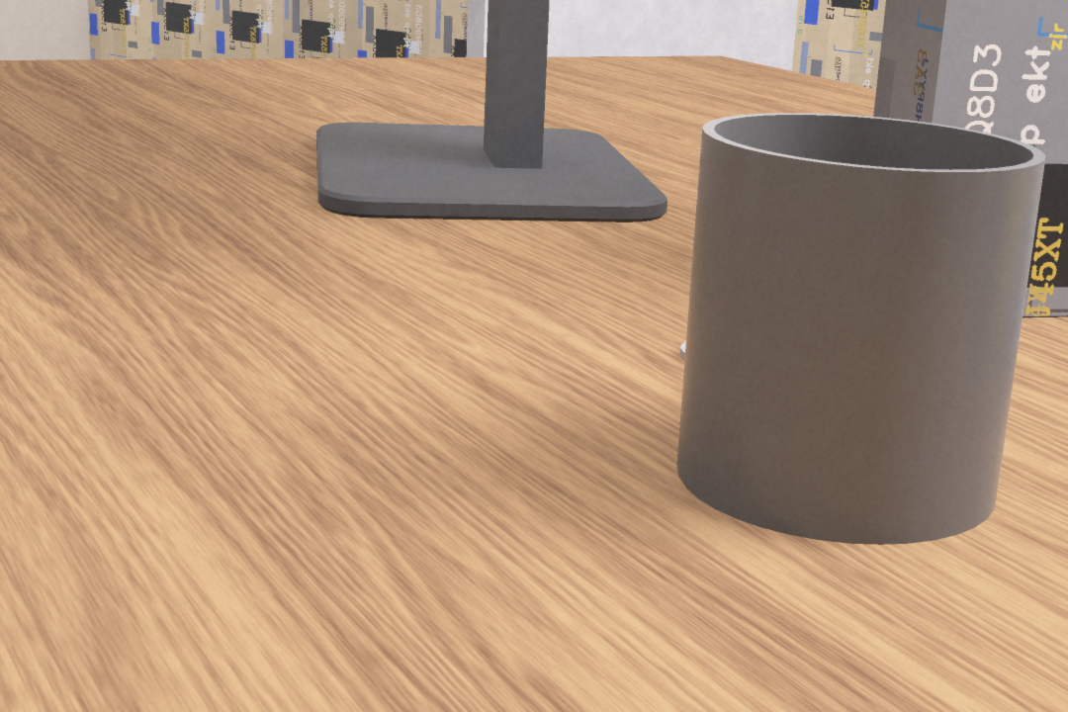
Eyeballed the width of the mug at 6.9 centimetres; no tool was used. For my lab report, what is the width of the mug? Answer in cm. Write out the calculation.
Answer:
Depth ≈ 39.4 cm
Edges: (689, 312), (1017, 345)
Size in the image = sqrt((1017 - 689)^2 + (345 - 312)^2) = 330 px
Focal length ≈ 1510 px
True size = depth * size in the image / focal length = 39.4 * 330 / 1510 = 8.6 cm
